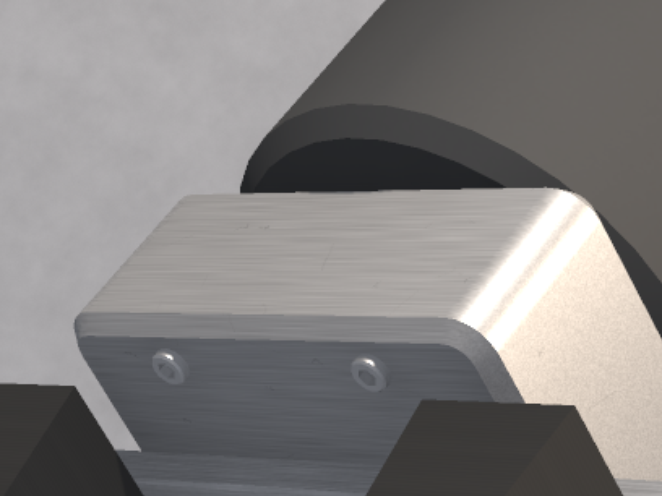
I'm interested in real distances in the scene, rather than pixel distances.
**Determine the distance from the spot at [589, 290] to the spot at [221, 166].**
316.7 cm

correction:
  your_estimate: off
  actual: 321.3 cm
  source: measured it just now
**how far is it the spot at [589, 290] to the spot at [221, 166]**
321.3 cm

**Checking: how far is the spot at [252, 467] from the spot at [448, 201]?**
4.4 cm

